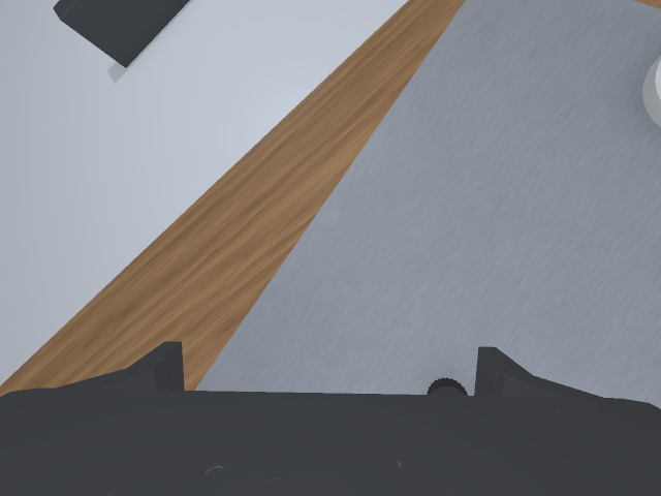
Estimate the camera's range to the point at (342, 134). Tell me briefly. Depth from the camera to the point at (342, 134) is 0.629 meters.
Relative to the camera, the point at (342, 134) sits at a depth of 0.629 meters.

